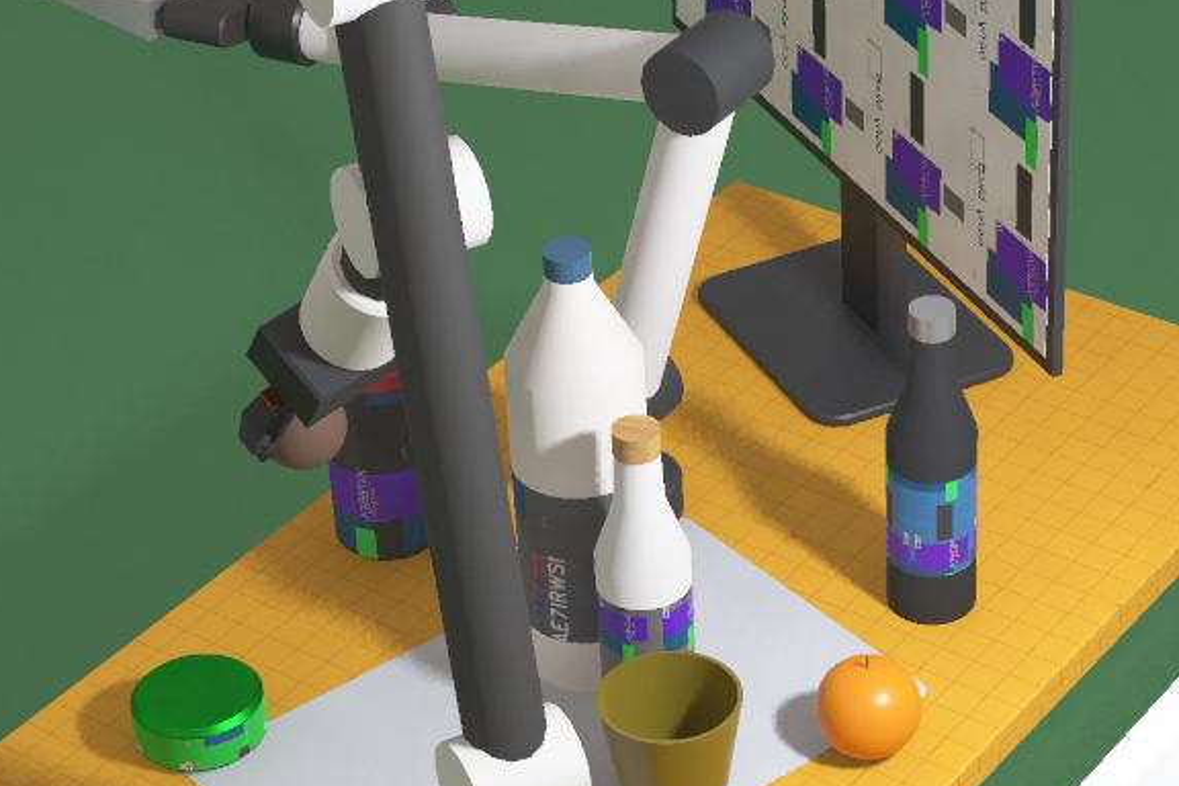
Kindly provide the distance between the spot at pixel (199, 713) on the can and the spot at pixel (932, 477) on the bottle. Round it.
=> Roughly 0.5 m.
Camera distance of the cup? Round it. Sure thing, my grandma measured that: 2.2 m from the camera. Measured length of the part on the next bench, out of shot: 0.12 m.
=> 2.2 m.
